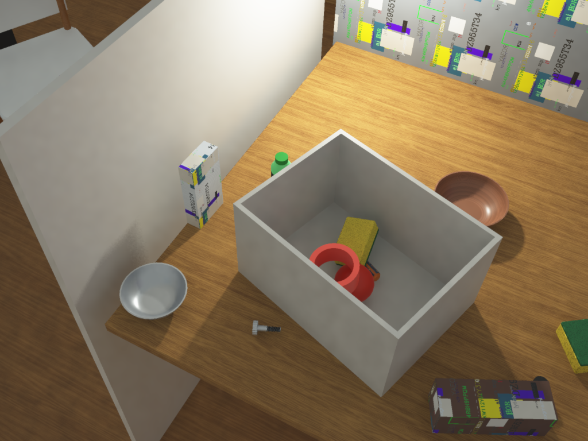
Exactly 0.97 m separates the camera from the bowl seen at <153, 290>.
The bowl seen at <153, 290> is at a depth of 0.97 m.
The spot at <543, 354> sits 0.92 m from the camera.
